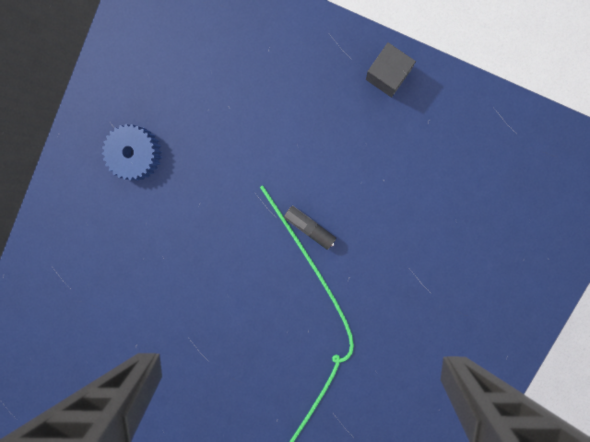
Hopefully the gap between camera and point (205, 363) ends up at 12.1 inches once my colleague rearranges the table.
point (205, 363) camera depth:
16 inches
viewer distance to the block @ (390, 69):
13.3 inches
